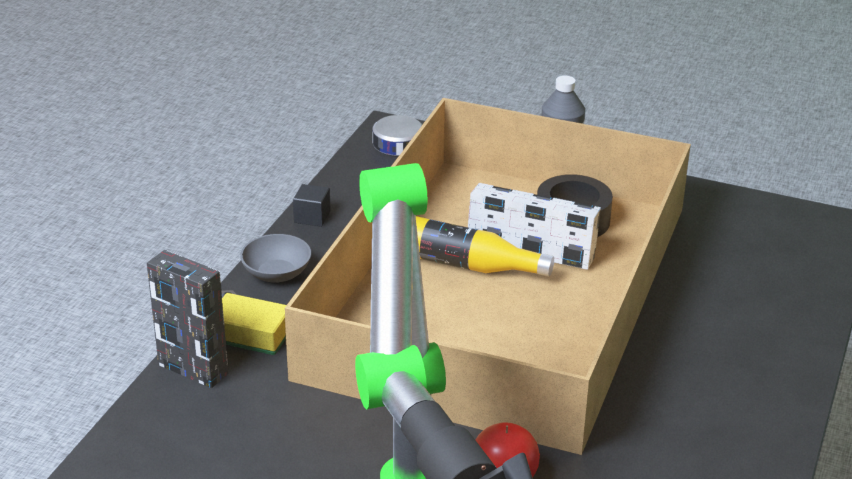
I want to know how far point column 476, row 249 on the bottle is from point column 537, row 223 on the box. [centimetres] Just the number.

10

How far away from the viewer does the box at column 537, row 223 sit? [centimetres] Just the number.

212

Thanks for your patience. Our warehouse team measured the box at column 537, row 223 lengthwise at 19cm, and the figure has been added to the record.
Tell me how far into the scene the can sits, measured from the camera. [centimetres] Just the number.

235

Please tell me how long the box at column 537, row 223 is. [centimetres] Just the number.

19

